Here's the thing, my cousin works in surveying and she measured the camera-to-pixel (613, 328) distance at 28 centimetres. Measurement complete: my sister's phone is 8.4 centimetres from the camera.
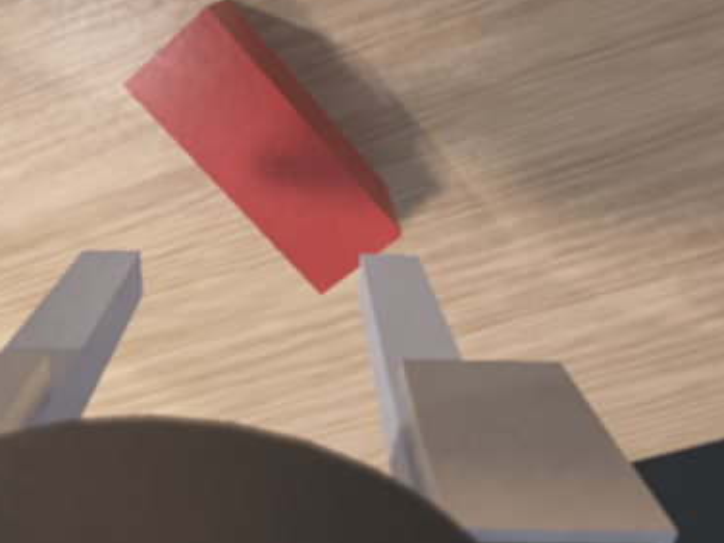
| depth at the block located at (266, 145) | 19 centimetres |
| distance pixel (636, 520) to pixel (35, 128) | 23 centimetres |
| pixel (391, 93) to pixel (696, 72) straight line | 11 centimetres |
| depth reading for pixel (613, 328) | 28 centimetres |
